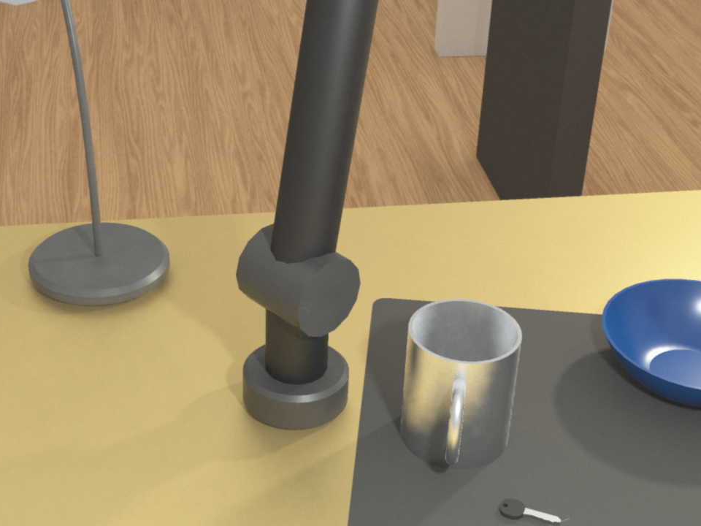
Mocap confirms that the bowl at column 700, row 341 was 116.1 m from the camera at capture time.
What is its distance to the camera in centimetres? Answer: 116.1 m can't be right. It looks like about 116.1 cm.
